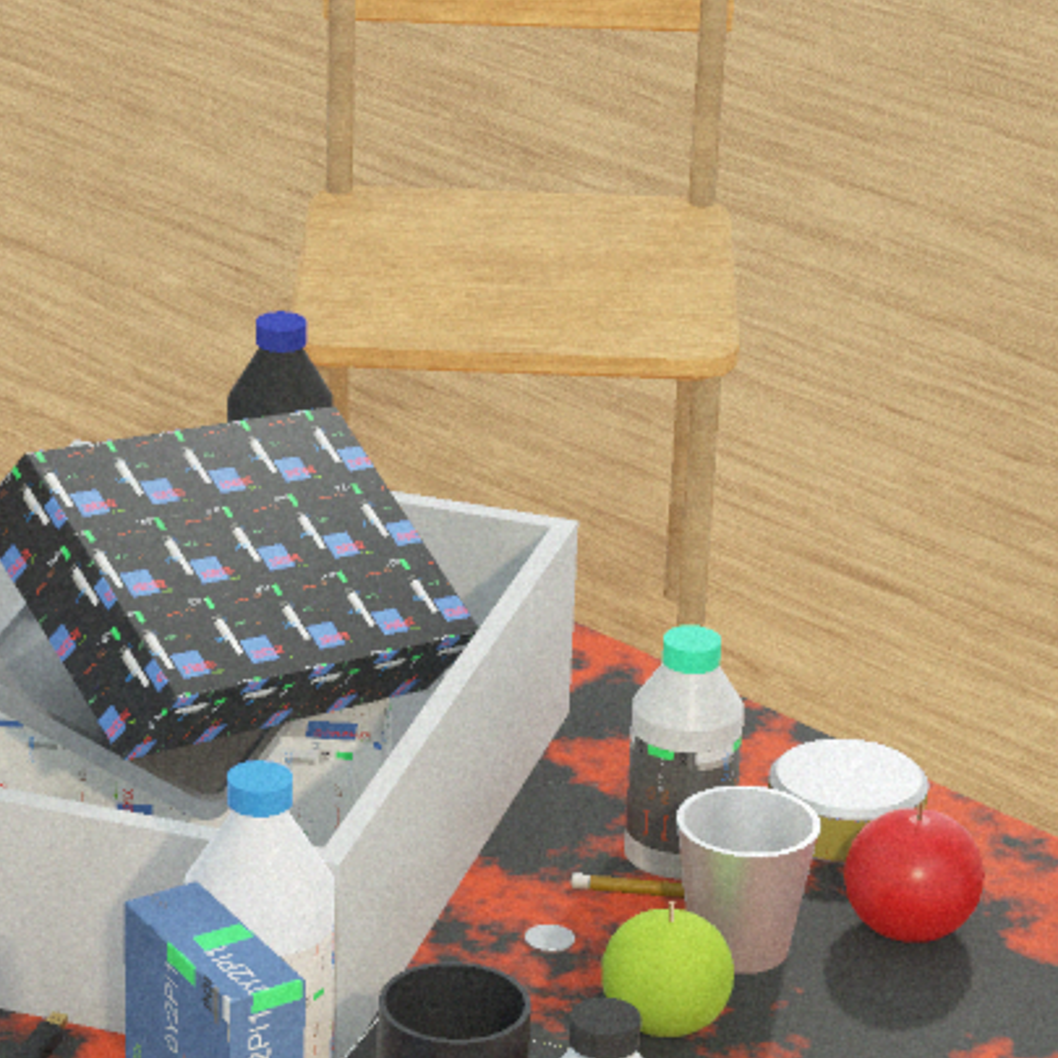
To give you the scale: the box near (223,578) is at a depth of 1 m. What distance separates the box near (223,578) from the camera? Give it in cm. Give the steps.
Depth = 100.0 cm, as given
No estimate is needed, so the answer is 100.0 cm.
